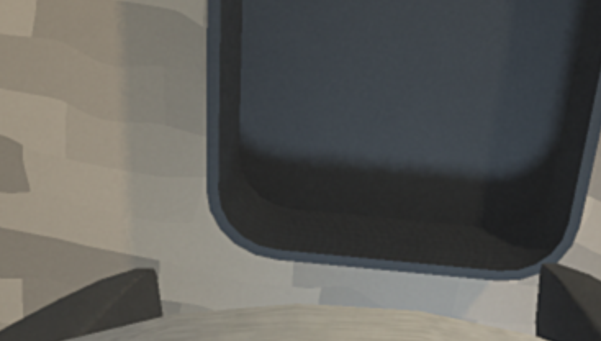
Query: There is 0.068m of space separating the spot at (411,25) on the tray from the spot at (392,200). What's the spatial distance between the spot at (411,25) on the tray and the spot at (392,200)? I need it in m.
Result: 0.068m
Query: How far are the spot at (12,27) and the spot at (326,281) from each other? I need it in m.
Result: It comes to 0.149m.
